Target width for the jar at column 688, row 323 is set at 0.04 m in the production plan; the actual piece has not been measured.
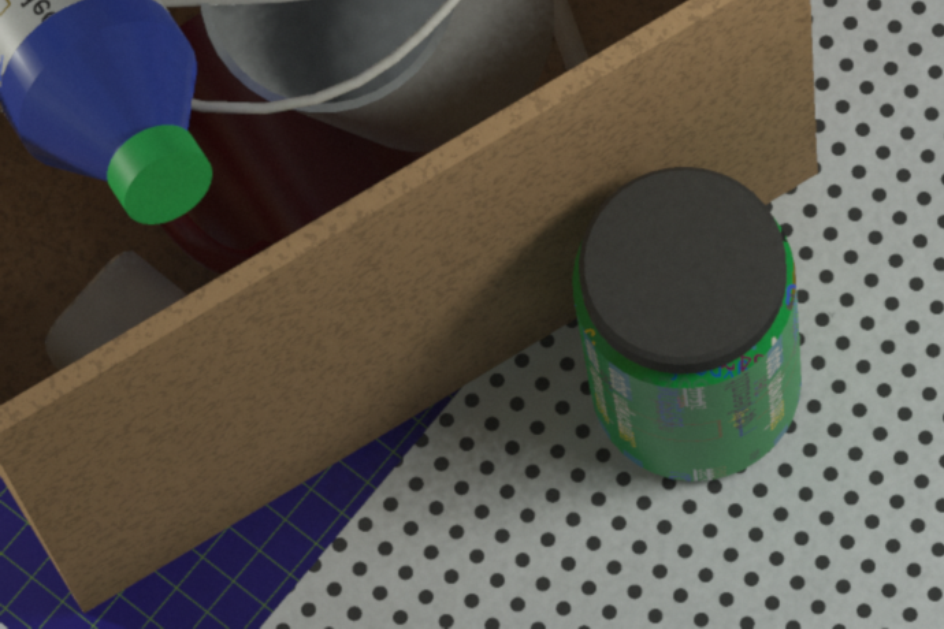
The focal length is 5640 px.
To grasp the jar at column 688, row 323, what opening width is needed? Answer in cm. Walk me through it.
Depth ≈ 186.3 cm
Edges: (581, 329), (798, 317)
Size in the image = √((798 - 581)² + (329 - 317)²) = 217 px
Physical size = depth × size in the image / focal length = 186.3 × 217 / 5640 = 7.2 cm
